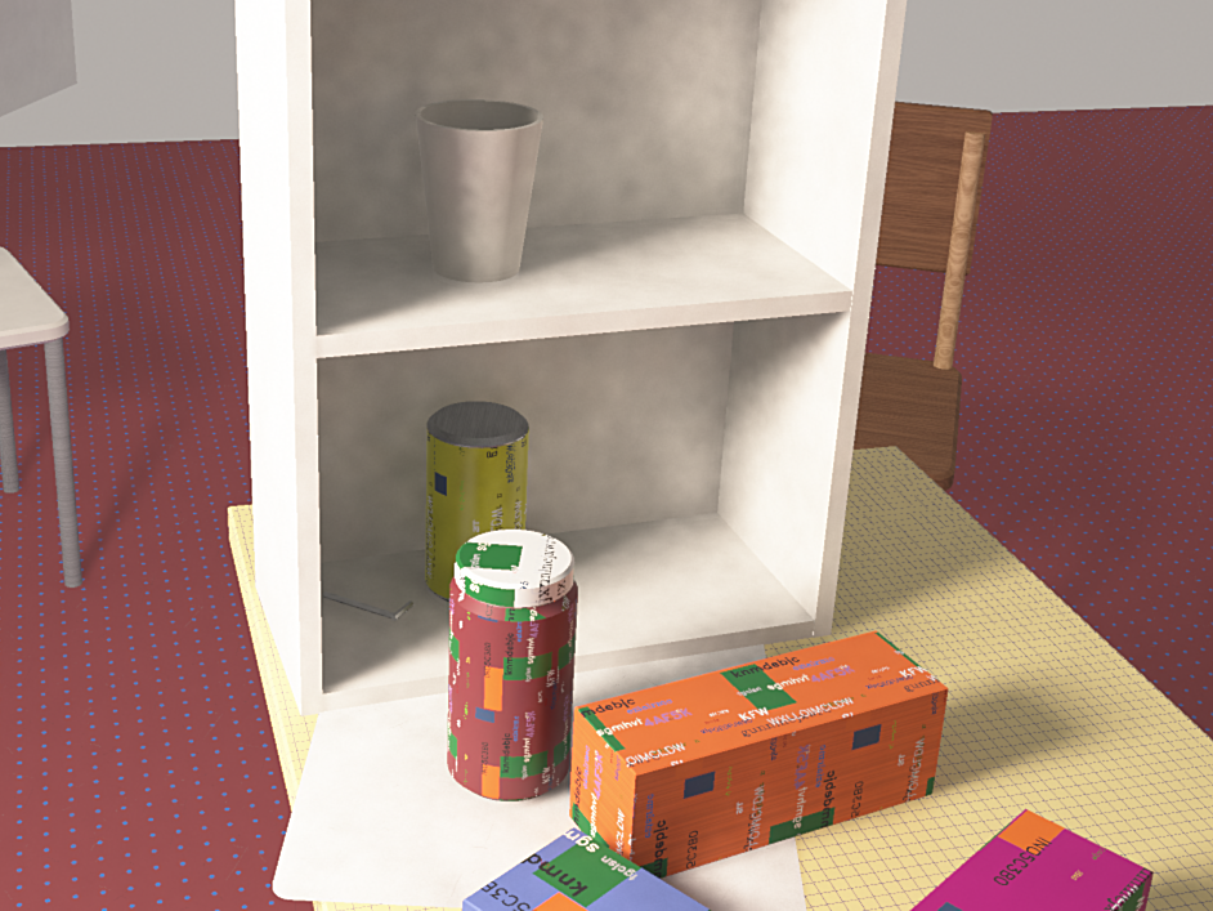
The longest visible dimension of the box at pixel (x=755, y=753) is 0.214 metres.
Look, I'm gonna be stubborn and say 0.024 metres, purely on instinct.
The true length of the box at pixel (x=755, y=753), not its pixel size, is 0.214 metres.
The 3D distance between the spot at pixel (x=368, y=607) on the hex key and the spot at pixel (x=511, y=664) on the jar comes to 0.222 metres.
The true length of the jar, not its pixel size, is 0.15 metres.
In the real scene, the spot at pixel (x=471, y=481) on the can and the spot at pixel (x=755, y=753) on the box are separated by 0.279 metres, point to point.
